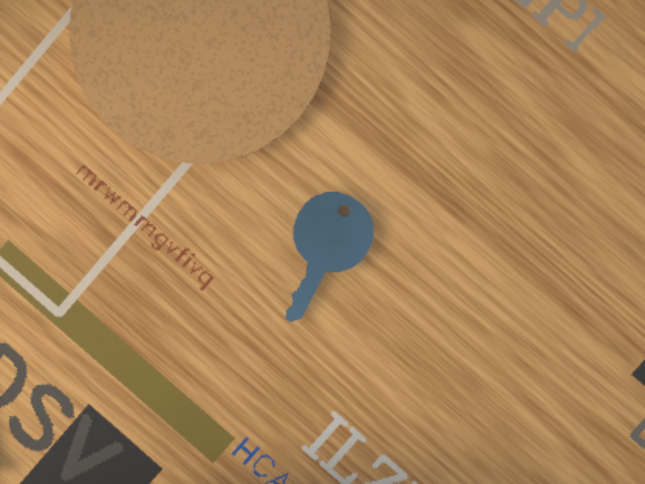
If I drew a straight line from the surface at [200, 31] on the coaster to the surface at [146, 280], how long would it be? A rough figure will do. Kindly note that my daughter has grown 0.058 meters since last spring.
0.08 meters.
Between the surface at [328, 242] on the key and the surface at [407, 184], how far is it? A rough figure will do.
0.03 meters.
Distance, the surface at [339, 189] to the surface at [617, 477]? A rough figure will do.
0.13 meters.
